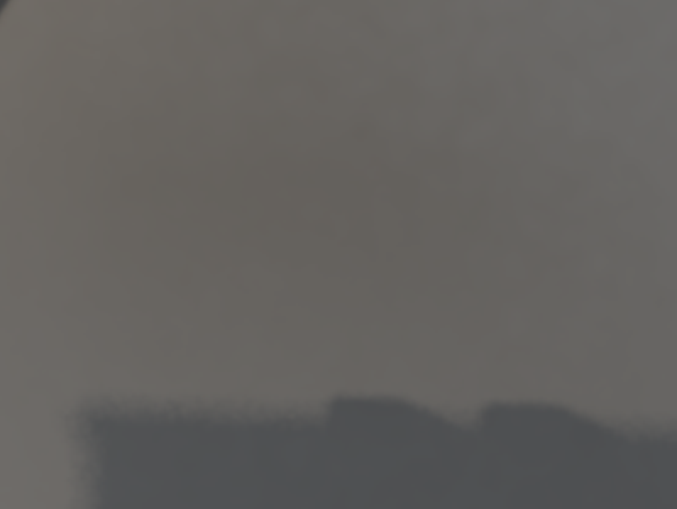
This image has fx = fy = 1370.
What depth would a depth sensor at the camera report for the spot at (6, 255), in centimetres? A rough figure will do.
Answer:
about 11 centimeters
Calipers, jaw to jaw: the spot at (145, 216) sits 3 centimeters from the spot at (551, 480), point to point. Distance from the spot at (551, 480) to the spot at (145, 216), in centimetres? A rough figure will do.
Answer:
3 centimeters
